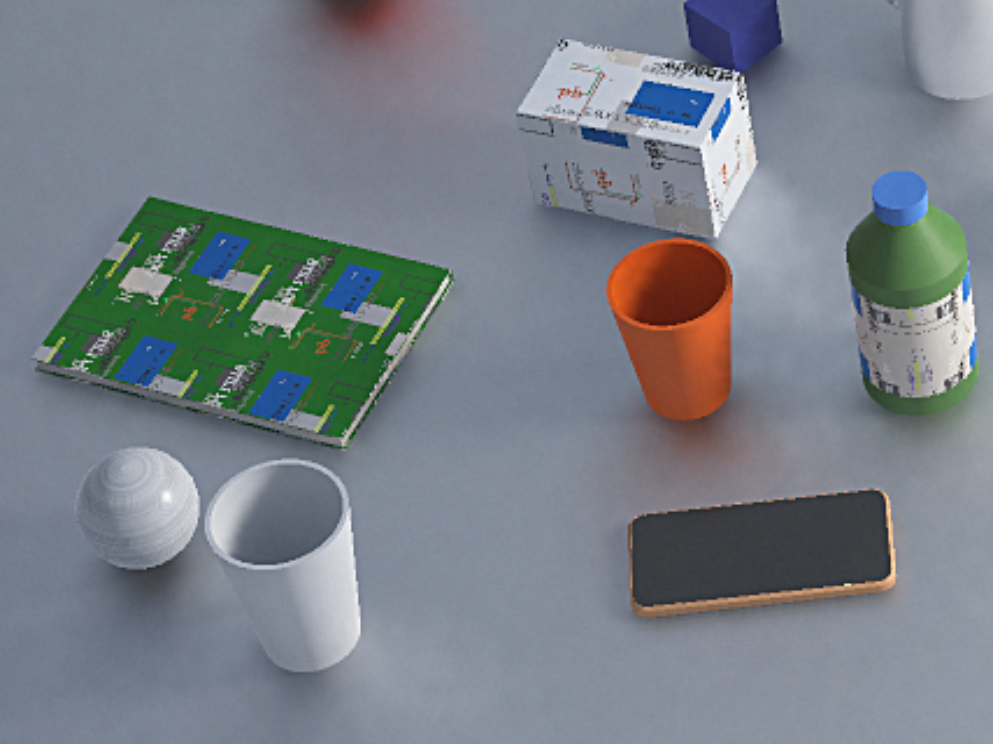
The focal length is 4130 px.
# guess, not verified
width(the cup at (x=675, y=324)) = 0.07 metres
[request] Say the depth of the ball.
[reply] 2.24 metres
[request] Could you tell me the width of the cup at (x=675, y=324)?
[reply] 0.06 metres
